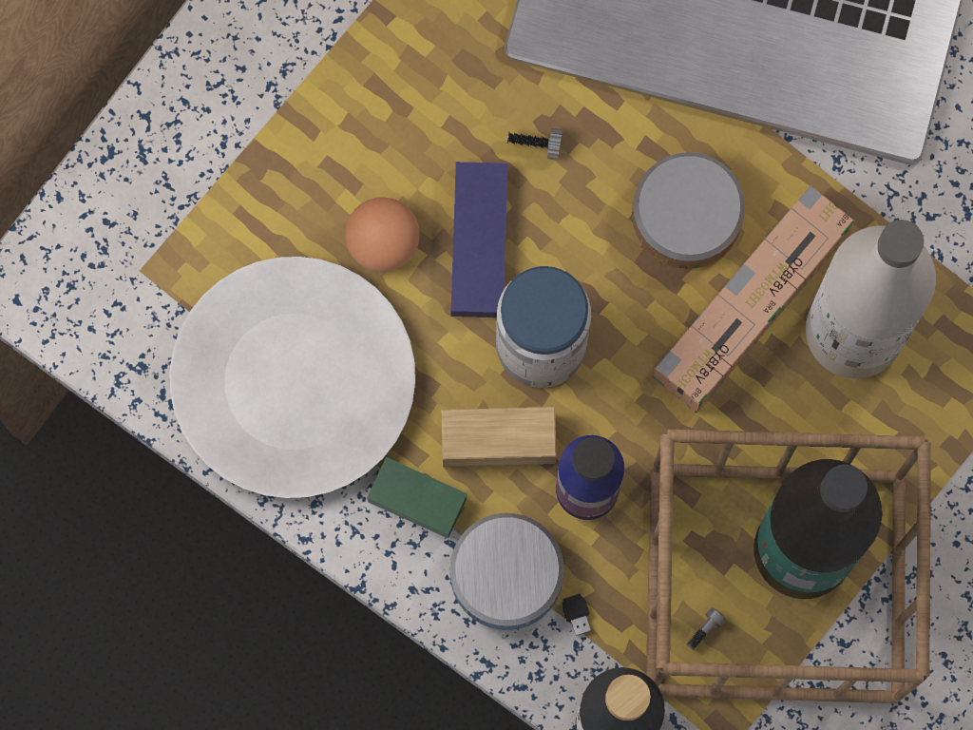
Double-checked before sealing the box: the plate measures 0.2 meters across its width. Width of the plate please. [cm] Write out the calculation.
Actual size ~ 20.0 cm, as given
No estimate is needed, so the answer is 20.0 cm.
